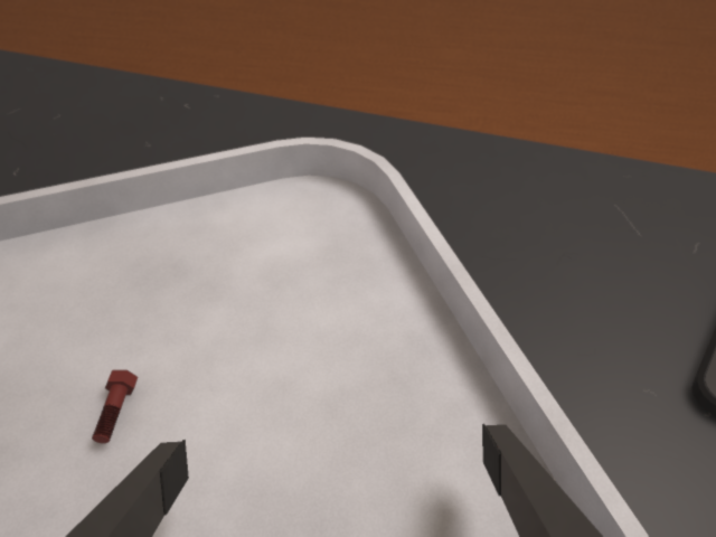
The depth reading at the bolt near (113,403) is 19.7 cm.
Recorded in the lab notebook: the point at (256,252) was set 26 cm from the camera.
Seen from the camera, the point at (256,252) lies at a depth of 26 cm.
